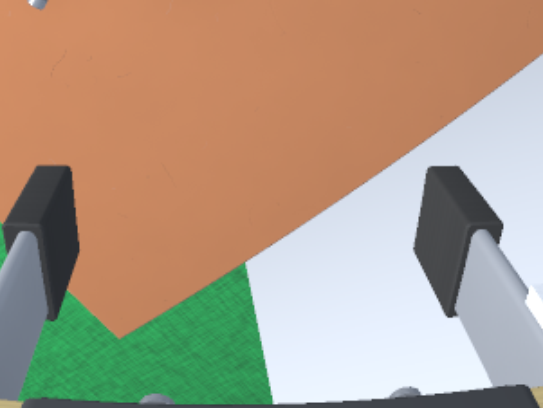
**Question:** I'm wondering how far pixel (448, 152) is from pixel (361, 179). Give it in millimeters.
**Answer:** 534

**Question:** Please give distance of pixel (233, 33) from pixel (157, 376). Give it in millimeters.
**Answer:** 1212

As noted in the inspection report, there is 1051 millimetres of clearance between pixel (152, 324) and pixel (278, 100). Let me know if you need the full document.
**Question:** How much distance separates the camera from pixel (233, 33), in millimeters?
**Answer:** 409

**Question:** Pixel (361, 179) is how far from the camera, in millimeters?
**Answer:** 477

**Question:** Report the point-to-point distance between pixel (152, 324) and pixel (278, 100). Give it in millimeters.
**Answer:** 1051

